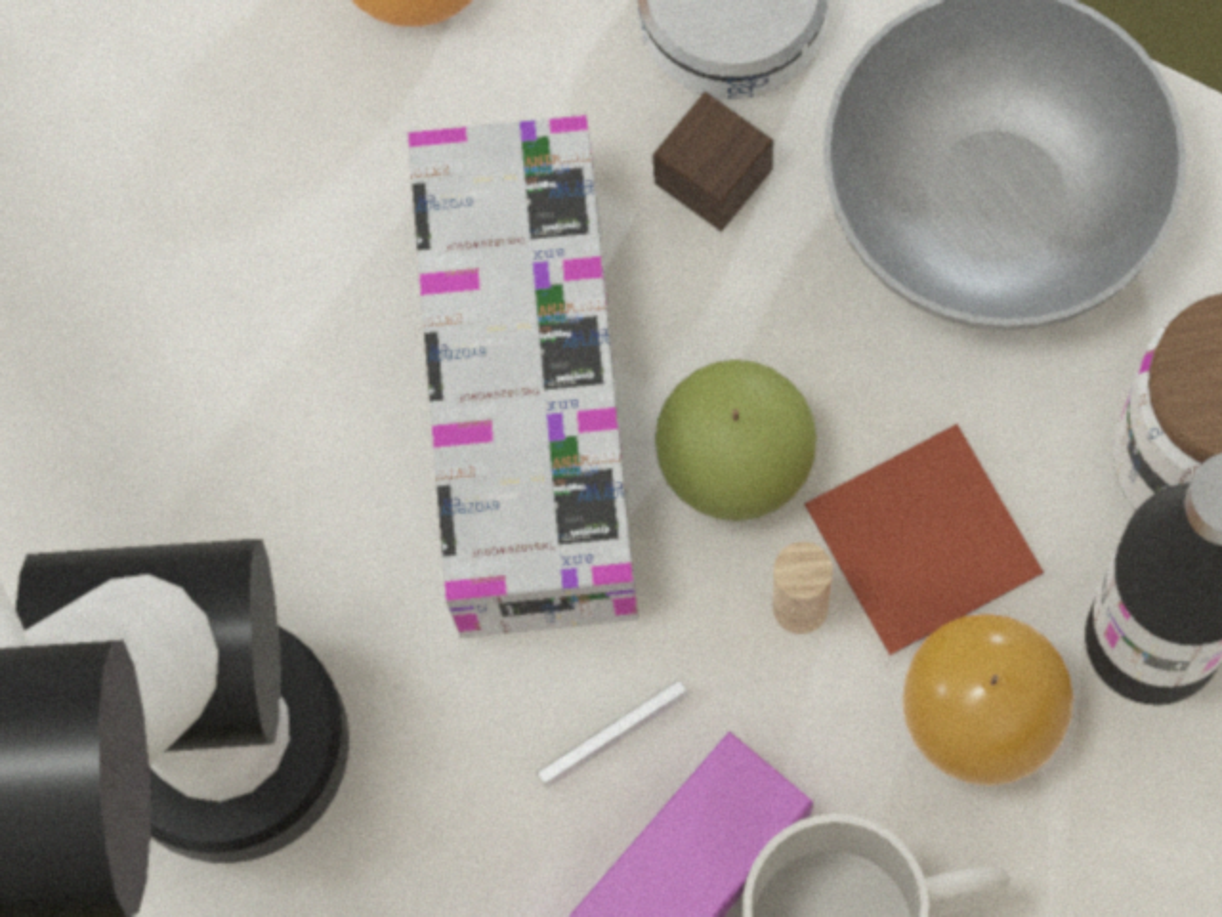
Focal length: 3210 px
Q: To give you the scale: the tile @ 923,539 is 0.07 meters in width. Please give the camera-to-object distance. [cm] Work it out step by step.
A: Actual size ≈ 7.0 cm (given)
Edge pixels: (846, 580), (999, 497)
Size in the image = √((999 - 846)² + (580 - 497)²) = 174 px
Depth = focal length · actual size / size in the image = 3210 · 7.0 / 174 = 129.1 cm
